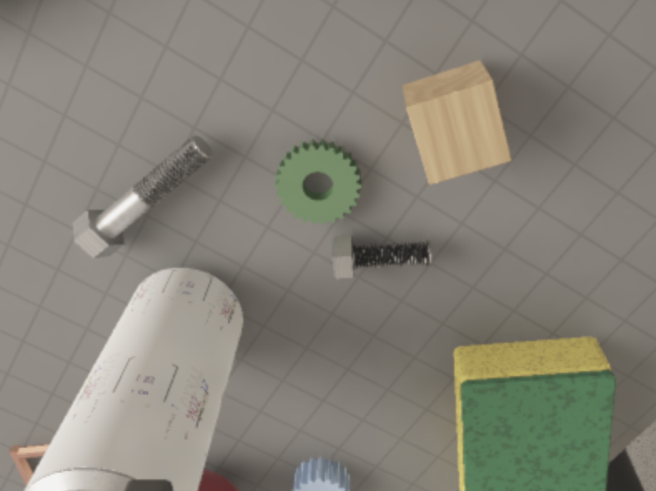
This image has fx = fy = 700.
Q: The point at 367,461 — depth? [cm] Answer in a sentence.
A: The point at 367,461 is at a depth of 38.1 cm.
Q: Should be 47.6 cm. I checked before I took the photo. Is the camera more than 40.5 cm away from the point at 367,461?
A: Yes.
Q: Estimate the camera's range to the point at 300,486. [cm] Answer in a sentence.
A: In camera coordinates, the point at 300,486 has a depth of 46.5 cm.
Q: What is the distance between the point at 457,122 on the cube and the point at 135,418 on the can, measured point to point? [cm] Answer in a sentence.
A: The segment joining the point at 457,122 on the cube and the point at 135,418 on the can has a length of 19.3 cm.
